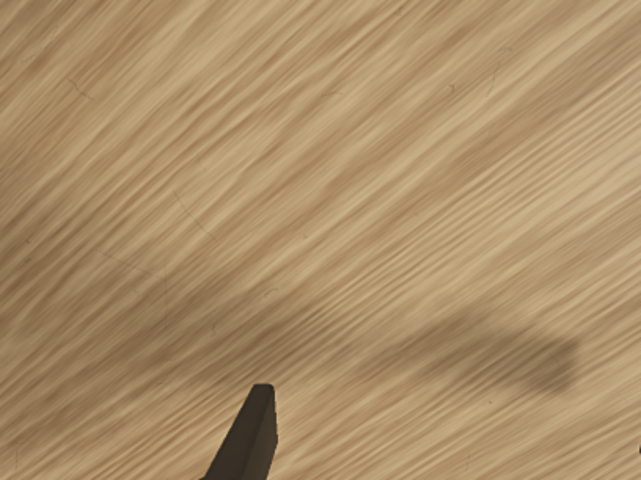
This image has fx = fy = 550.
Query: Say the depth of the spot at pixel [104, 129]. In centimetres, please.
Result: It's roughly 13.2 centimeters from the lens.
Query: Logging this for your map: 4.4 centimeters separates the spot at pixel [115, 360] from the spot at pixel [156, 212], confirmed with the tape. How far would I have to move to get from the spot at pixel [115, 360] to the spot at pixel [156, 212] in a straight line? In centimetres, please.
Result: It comes to 4.4 centimeters.
